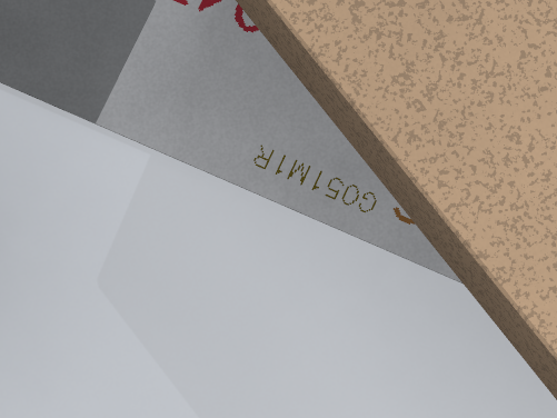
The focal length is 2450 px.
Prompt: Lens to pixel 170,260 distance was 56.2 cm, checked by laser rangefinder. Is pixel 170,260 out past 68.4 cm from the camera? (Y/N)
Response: N.

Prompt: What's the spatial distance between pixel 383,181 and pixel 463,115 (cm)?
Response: 3.5

